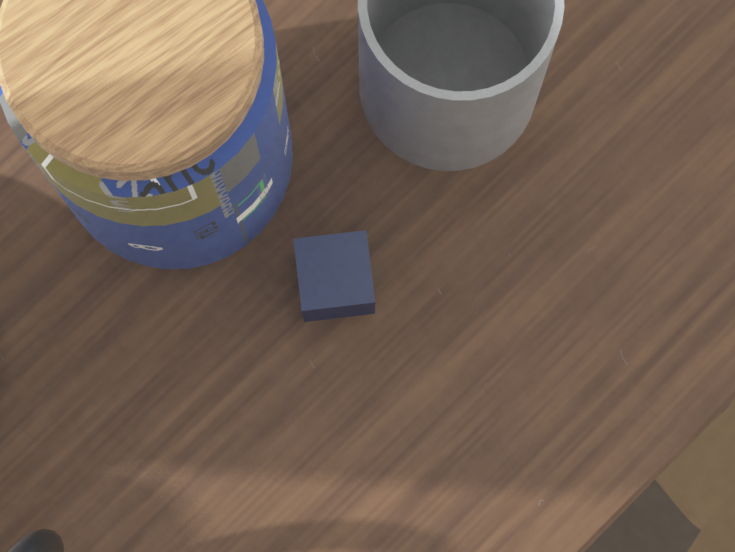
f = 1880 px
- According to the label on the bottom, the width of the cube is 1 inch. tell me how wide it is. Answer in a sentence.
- The span of the cube from edge to edge is 1 inch.
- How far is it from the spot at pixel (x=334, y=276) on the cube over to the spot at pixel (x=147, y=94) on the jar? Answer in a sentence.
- Between the spot at pixel (x=334, y=276) on the cube and the spot at pixel (x=147, y=94) on the jar, the distance is 5.3 inches.
